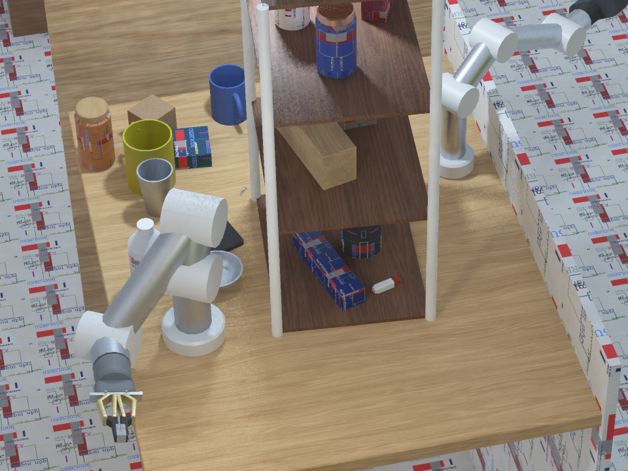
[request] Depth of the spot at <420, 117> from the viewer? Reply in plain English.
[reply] Depth: 4.14 m.
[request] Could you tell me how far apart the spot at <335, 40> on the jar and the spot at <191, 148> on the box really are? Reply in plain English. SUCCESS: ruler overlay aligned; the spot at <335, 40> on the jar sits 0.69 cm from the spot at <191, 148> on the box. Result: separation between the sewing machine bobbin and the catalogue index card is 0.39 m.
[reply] It looks closer to 0.69 m, so I'd double-check that 0.69 cm.
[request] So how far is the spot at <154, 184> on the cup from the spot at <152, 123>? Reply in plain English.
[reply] ~0.16 m
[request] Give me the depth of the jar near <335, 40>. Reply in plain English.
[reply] Roughly 3.41 m.
